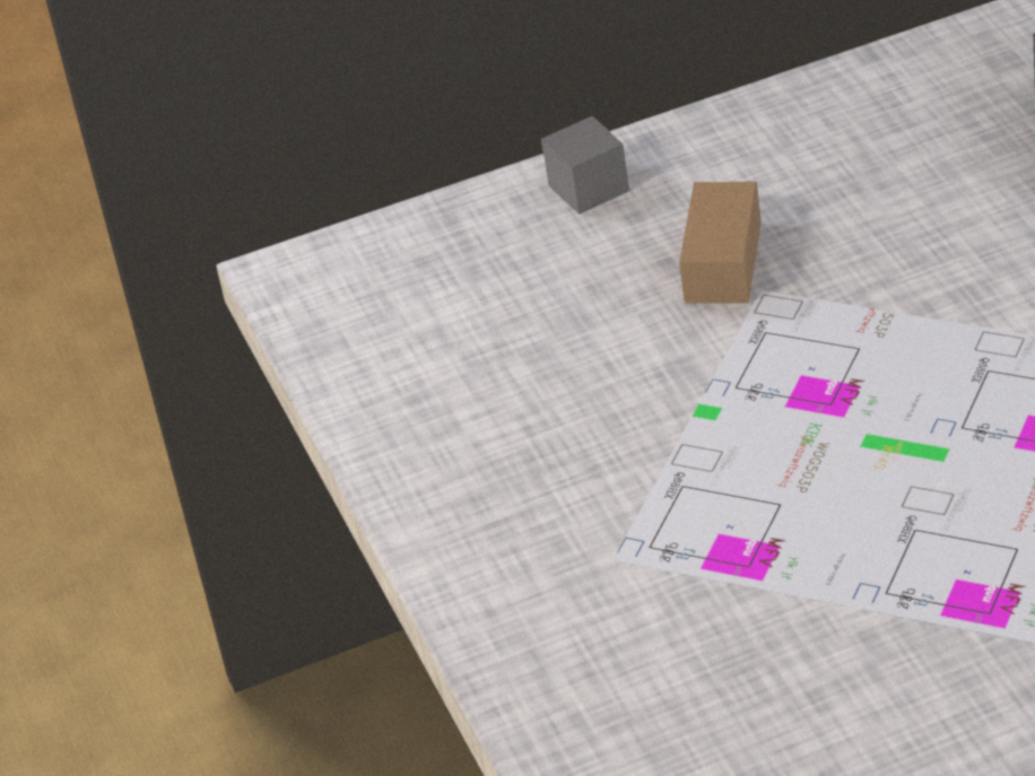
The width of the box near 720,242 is 0.04 m.
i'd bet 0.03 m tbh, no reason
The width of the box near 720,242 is 0.04 m.
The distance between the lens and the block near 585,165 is 1.8 m.
